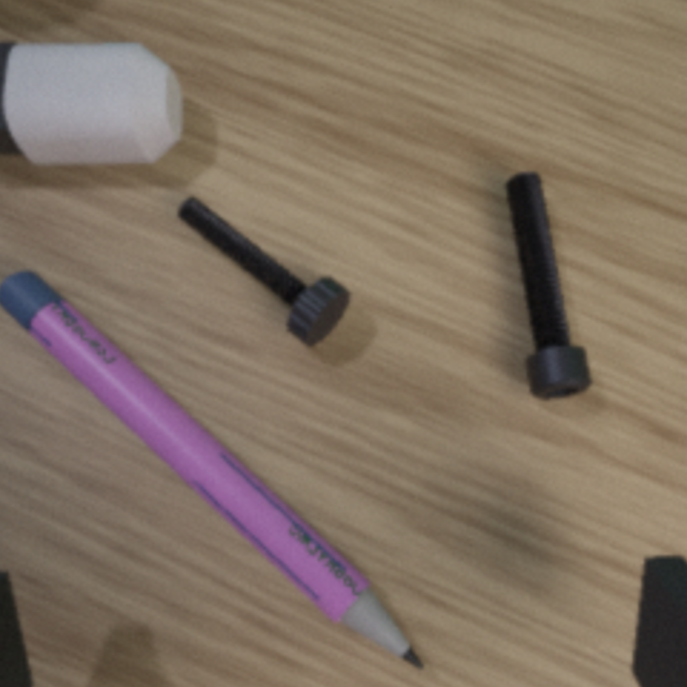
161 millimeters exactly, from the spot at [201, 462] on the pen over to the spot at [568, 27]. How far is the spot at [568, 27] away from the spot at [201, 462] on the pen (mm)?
161 millimeters
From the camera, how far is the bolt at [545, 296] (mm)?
164 millimeters
